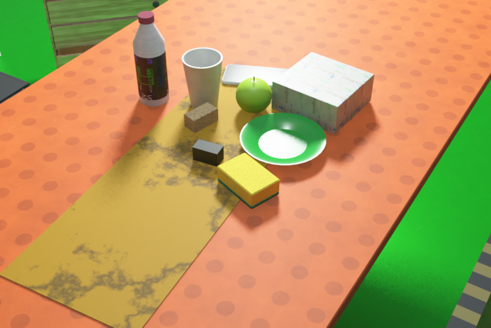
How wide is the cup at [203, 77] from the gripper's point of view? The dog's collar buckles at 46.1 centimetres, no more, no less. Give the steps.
Depth ≈ 126.6 cm
Endpoints: (185, 78), (220, 76)
Size in the image = sqrt((220 - 185)^2 + (78 - 76)^2) = 35 px
Focal length ≈ 660 px
Physical size = depth * size in the image / focal length = 126.6 * 35 / 660 = 6.7 cm
